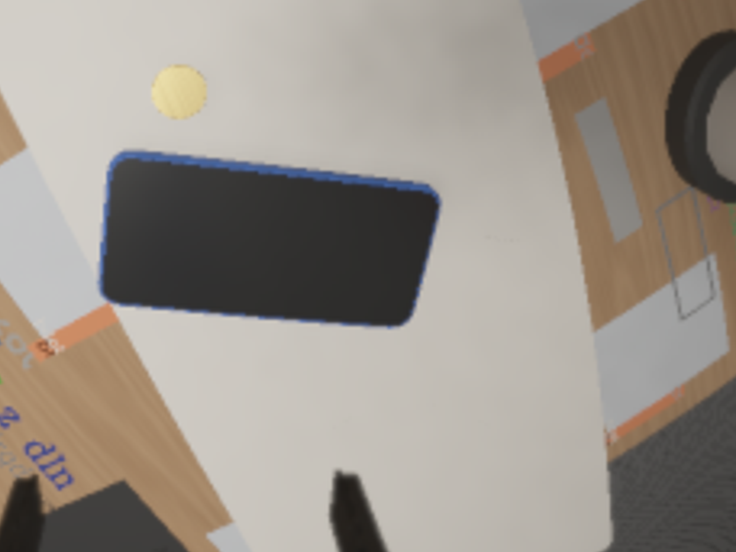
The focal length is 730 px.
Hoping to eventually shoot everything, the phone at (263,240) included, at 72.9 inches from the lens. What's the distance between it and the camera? 12.5 inches.
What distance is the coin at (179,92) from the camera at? 11.3 inches.
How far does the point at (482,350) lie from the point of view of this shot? 15.2 inches.
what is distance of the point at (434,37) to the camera 12.1 inches.
